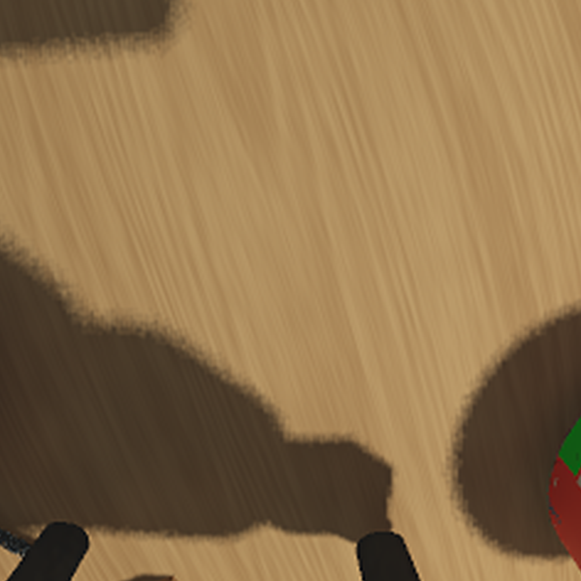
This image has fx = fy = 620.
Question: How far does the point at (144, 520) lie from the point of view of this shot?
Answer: About 16.1 cm

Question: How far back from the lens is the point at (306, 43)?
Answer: About 13.2 cm

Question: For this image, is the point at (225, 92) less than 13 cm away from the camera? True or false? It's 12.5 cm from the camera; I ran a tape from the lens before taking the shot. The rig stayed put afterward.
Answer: True

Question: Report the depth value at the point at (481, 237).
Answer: About 13.3 cm

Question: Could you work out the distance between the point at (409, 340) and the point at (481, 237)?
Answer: About 2.8 cm

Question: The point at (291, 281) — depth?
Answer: About 13.5 cm

